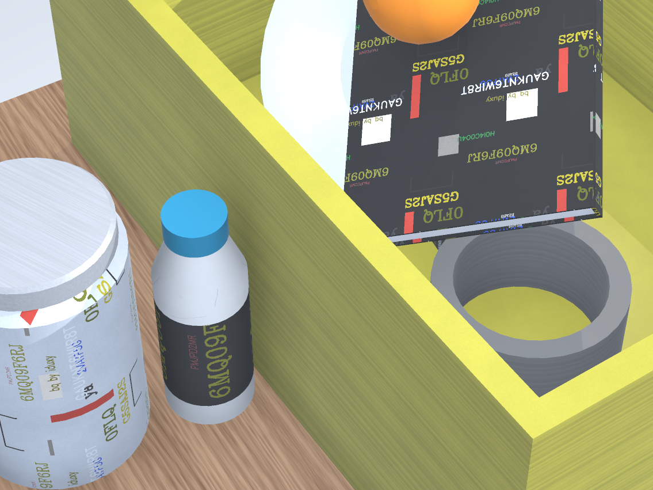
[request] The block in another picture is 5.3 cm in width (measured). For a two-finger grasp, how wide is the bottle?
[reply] 4.4 cm.
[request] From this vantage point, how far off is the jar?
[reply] 73.6 cm.
